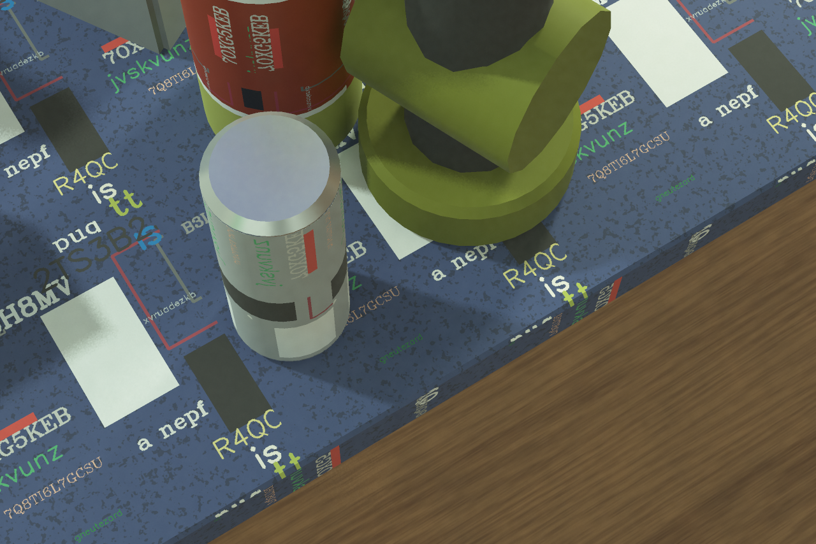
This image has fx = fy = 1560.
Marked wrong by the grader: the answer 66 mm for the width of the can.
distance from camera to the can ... 572 mm
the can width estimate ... 52 mm
